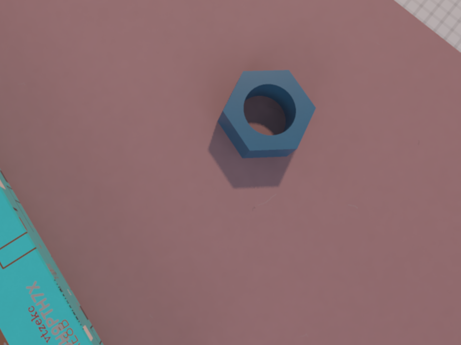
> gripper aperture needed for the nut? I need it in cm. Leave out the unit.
3.8
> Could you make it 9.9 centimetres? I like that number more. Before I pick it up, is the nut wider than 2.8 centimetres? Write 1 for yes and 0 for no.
1
